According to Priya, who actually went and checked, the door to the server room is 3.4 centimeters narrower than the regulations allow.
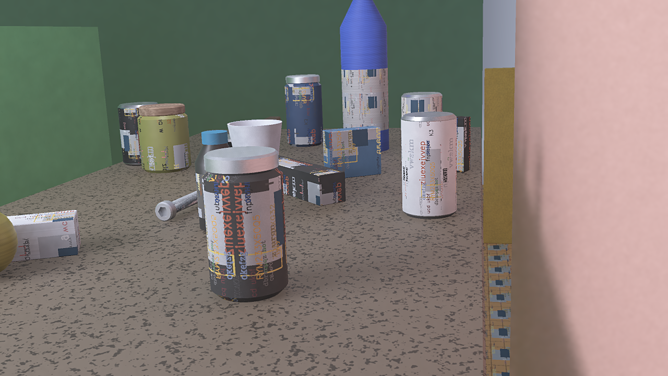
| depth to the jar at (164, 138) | 118 centimeters |
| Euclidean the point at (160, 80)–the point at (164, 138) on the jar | 262.2 centimeters |
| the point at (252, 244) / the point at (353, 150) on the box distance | 53.3 centimeters |
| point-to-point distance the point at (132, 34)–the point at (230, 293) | 320.6 centimeters |
